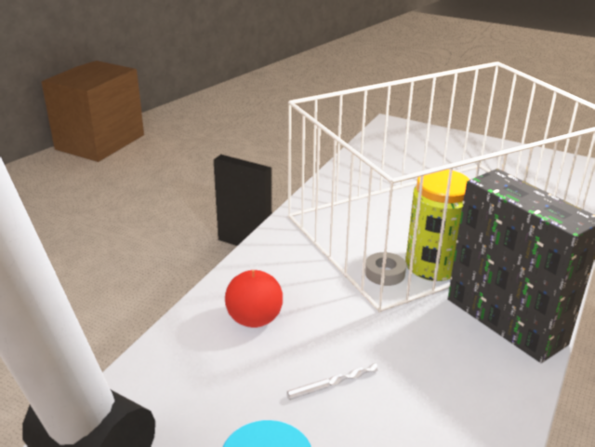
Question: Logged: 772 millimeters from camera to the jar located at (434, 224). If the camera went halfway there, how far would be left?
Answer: 386 millimeters

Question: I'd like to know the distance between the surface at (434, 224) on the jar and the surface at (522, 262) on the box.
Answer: 121 millimeters

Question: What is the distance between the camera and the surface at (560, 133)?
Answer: 2675 millimeters

